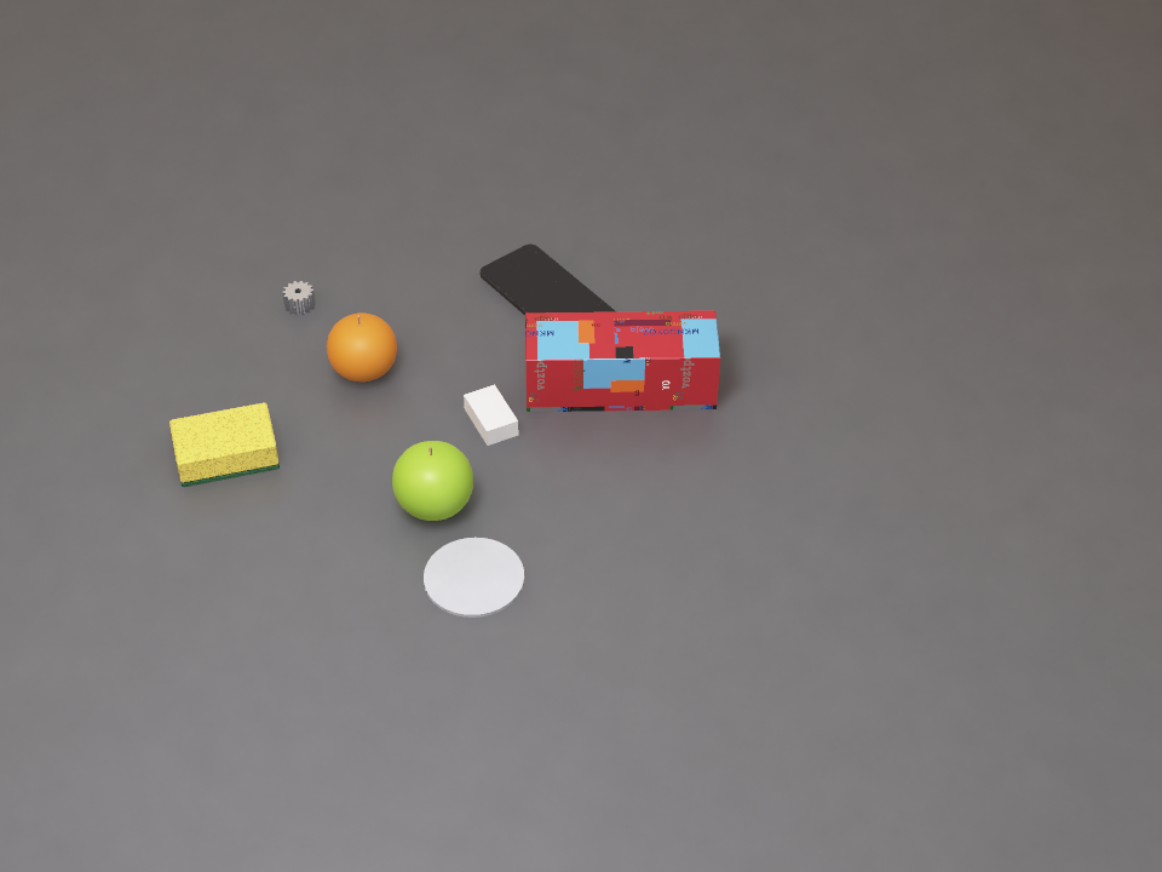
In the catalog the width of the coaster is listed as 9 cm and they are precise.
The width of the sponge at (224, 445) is 9 cm.
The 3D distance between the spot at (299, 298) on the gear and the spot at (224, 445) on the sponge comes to 23 cm.
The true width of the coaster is 9 cm.
